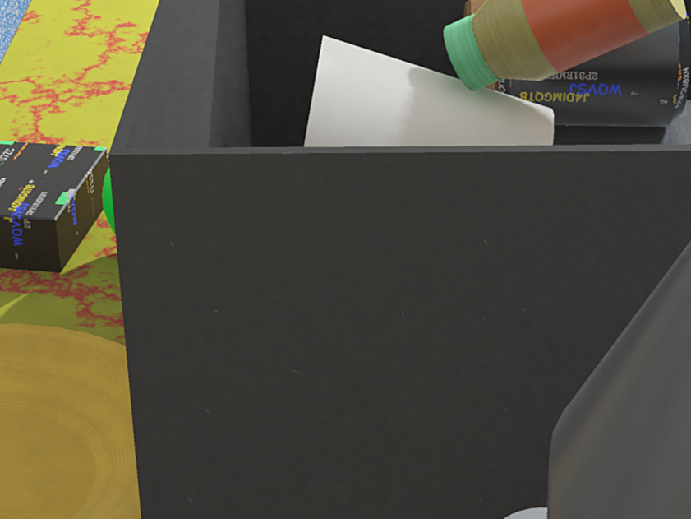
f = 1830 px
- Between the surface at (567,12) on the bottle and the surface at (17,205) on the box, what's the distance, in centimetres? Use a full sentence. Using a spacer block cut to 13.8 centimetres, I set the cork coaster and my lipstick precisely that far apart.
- The surface at (567,12) on the bottle and the surface at (17,205) on the box are 31.5 centimetres apart.
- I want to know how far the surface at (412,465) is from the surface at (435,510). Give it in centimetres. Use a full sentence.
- From the surface at (412,465) to the surface at (435,510) it is 1.8 centimetres.
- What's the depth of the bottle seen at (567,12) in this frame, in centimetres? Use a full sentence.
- The range from the camera to the bottle seen at (567,12) is 74 centimetres.
